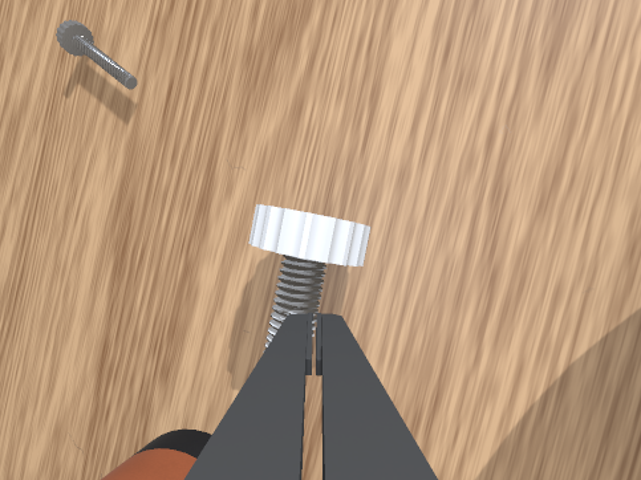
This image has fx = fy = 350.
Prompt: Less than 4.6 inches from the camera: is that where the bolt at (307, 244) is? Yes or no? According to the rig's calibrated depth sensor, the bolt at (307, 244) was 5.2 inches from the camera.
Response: No

